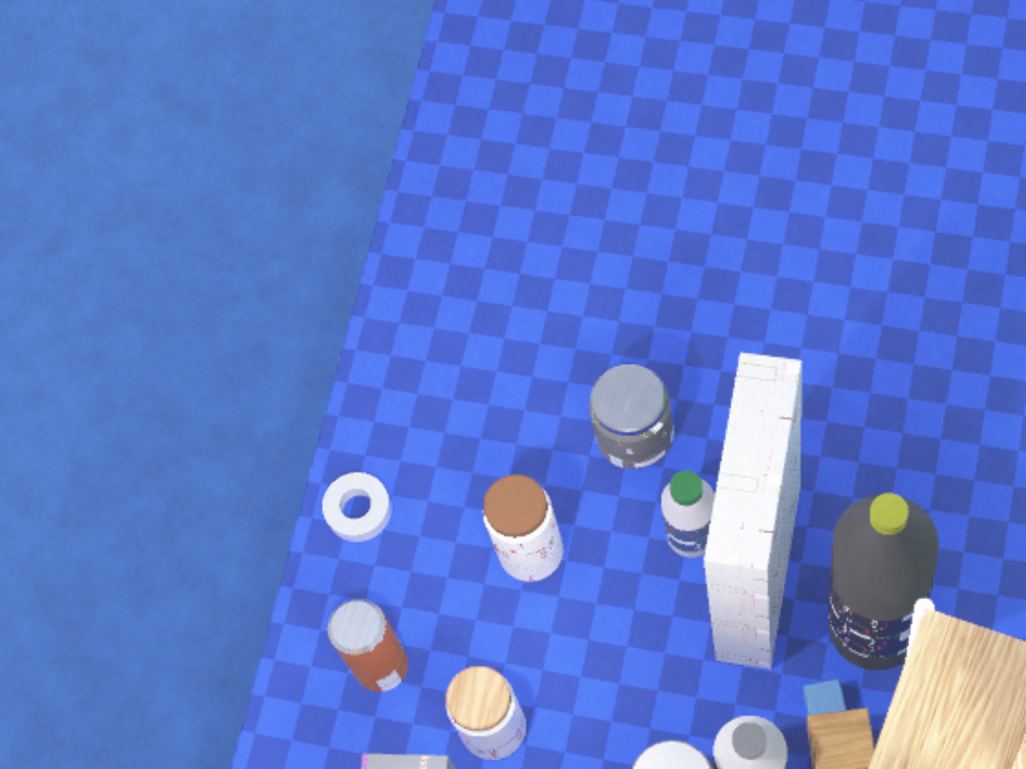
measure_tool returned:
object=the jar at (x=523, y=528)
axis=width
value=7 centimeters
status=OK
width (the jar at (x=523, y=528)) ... 7 centimeters.
